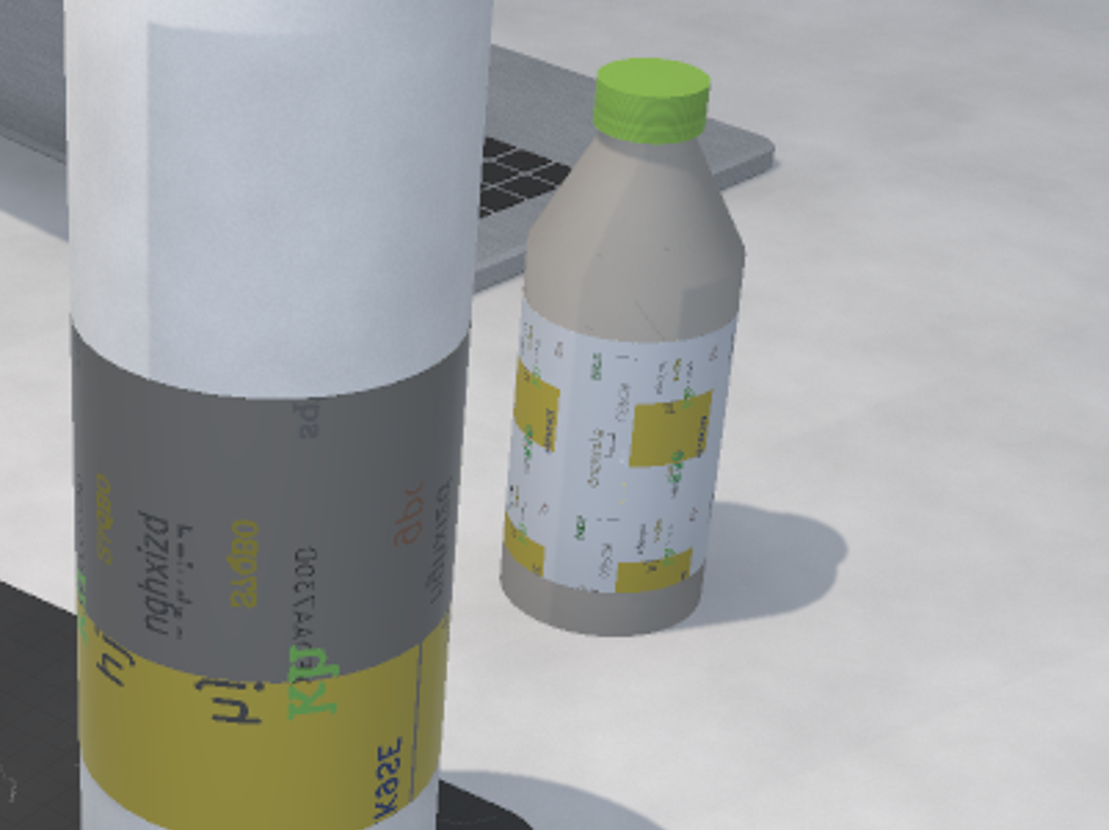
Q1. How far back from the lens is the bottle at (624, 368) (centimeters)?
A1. Roughly 68.7 centimetres

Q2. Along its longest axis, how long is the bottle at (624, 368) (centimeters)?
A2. Roughly 16.4 centimetres

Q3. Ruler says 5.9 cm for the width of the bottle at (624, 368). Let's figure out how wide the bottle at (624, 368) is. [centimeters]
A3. 5.9 centimetres

